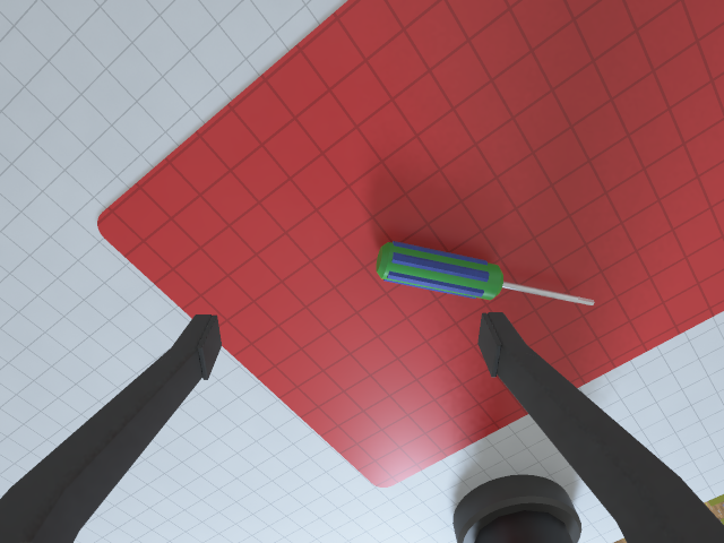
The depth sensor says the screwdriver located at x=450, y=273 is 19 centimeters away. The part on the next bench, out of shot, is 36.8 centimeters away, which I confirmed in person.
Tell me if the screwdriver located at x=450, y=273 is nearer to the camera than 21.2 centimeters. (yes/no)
yes
